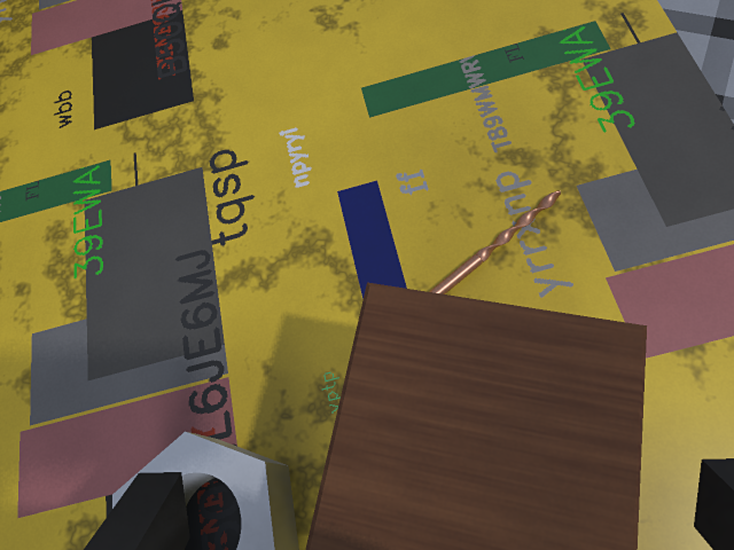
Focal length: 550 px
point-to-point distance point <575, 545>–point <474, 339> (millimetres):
37
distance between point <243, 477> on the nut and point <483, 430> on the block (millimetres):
63
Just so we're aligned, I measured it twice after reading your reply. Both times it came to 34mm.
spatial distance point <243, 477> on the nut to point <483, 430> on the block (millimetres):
34
